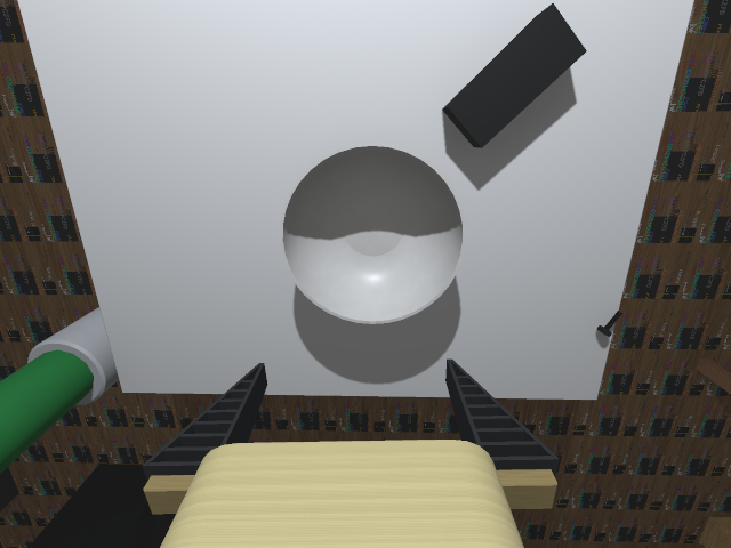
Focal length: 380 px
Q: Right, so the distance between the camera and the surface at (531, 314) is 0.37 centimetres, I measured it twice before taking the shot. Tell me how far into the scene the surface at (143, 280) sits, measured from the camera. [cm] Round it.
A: The surface at (143, 280) sits about 42 centimetres away.
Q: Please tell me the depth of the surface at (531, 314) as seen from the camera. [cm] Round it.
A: That 0.37 centimetres doesn't fit this picture. I'd estimate 42 centimetres.
